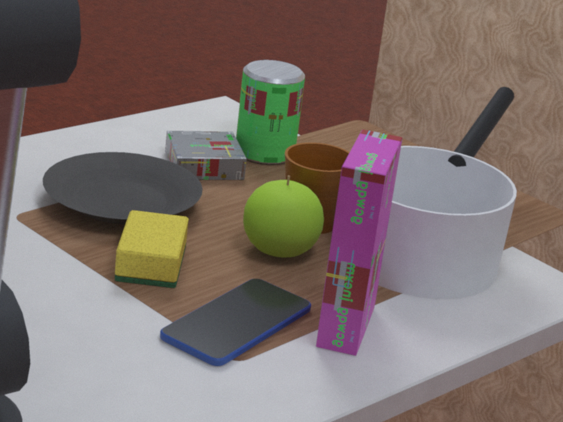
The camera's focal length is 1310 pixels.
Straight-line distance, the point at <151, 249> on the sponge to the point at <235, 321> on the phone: 0.119 metres.
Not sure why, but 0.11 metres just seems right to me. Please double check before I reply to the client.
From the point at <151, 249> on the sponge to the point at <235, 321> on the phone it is 0.119 metres.
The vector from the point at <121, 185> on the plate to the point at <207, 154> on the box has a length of 0.111 metres.
